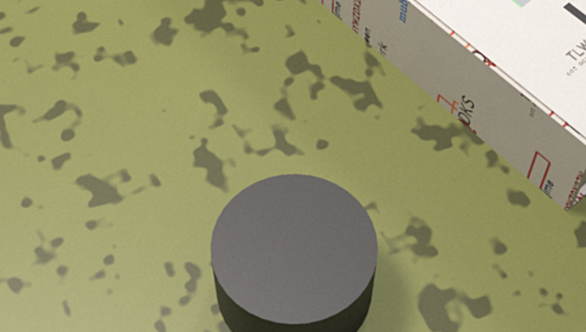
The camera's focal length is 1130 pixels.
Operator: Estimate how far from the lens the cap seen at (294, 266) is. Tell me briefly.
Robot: Its depth is about 25.6 cm.
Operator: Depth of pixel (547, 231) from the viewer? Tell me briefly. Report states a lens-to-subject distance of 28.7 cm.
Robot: The camera is 28.7 cm from pixel (547, 231).
